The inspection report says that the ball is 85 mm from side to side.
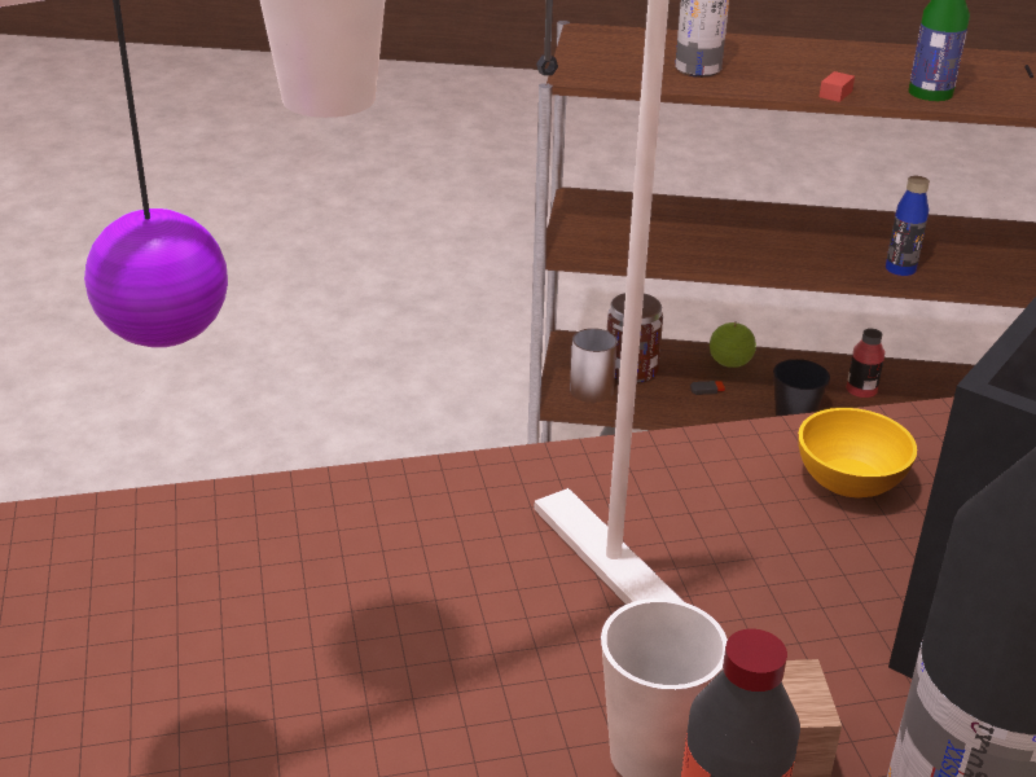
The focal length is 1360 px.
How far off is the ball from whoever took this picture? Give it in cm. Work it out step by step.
True size ≈ 8.5 cm, as given
Endpoints: (84, 278), (227, 278)
Size in pixels = 227 - 84 = 143 px
Distance from the camera = focal length * true size / size in pixels = 1360 * 8.5 / 143 = 80.8 cm
